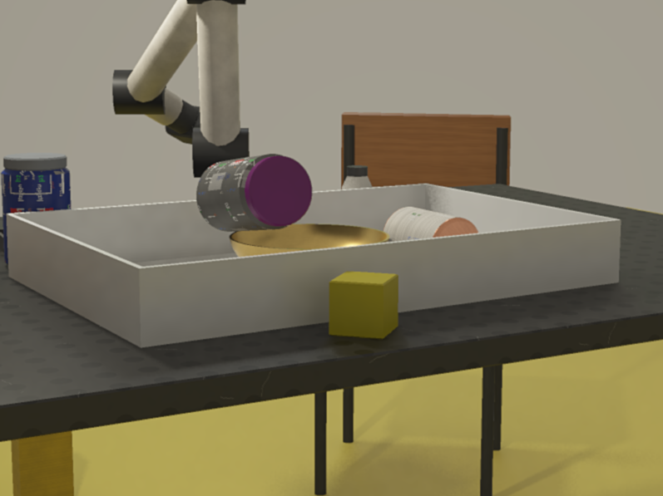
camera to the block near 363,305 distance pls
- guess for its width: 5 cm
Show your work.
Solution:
Real span ≈ 6.9 cm
Edge pixels: (329, 305), (398, 305)
Span in pixels = 398 − 329 = 69 px
Focal length ≈ 1290 px
Distance from the camera = focal length × real span ÷ span in pixels = 1290 × 6.9 ÷ 69 = 129.0 cm
